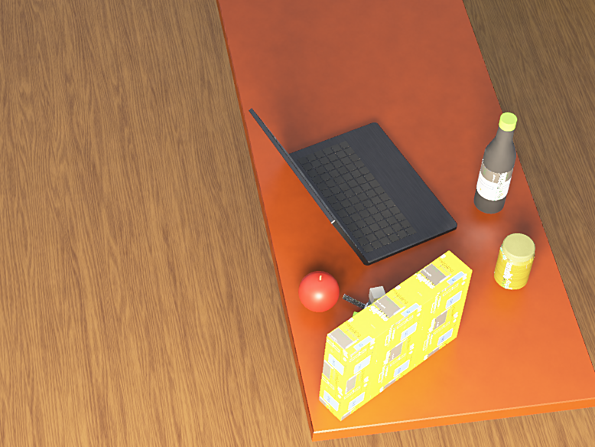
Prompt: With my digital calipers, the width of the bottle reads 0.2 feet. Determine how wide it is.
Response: 0.2 feet.

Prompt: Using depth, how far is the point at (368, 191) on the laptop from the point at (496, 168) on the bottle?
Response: 0.9 feet.

